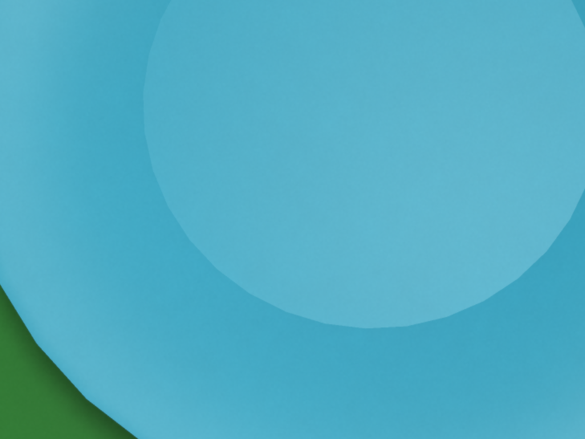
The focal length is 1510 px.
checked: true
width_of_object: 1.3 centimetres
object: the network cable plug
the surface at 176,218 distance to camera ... 34.3 centimetres
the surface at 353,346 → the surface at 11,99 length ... 9.4 centimetres
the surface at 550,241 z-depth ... 34.1 centimetres
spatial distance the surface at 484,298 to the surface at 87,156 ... 9.4 centimetres
